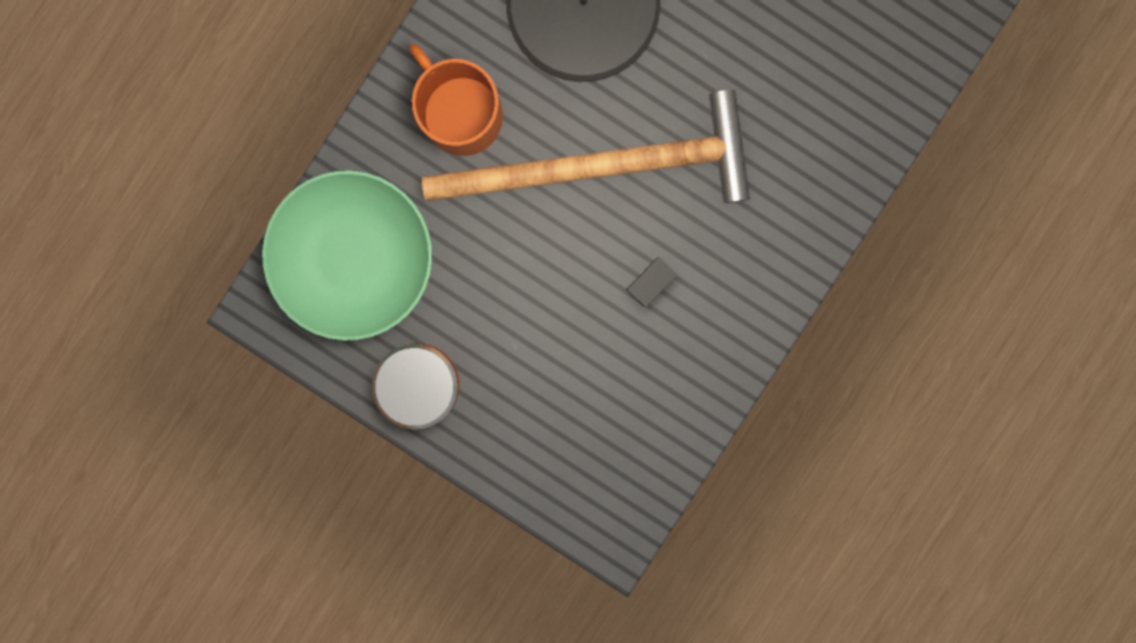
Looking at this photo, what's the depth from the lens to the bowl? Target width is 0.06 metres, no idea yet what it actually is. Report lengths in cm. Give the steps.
Physical size ≈ 16.6 cm
Edges: (263, 255), (430, 255)
Apparent size = 430 - 263 = 167 px
Focal length ≈ 1330 px
Depth = focal length · physical size / apparent size = 1330 · 16.6 / 167 = 132.2 cm
